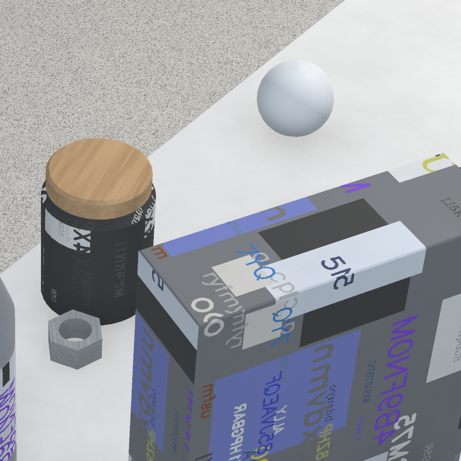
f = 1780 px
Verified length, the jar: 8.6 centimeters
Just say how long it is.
8.6 centimeters

